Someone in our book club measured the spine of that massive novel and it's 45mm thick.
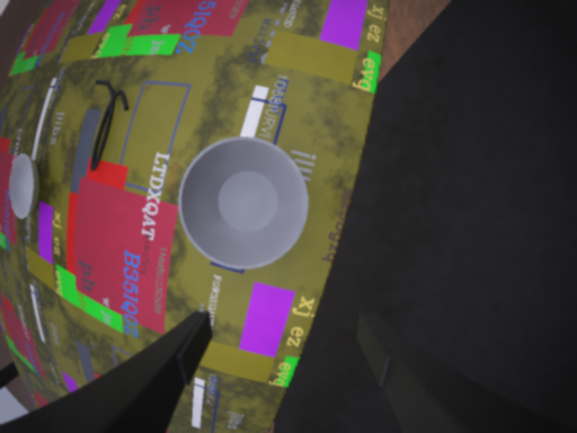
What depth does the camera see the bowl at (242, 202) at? The scene depth at the bowl at (242, 202) is 247mm.
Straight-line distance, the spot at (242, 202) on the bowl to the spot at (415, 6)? Measured point to point, the spot at (242, 202) on the bowl and the spot at (415, 6) are 1404mm apart.
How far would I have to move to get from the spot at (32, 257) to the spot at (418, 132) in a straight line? Measured in 3D, the distance from the spot at (32, 257) to the spot at (418, 132) is 828mm.
